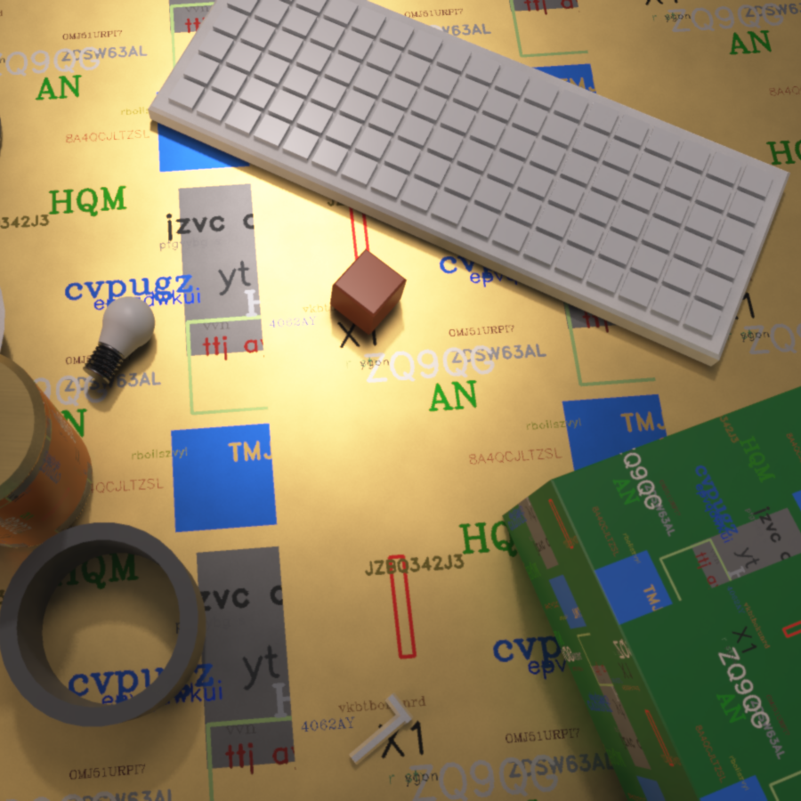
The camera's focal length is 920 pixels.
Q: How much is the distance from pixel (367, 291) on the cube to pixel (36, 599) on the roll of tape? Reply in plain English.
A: Roughly 234 millimetres.
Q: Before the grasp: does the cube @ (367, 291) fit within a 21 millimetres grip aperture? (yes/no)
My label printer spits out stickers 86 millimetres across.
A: no
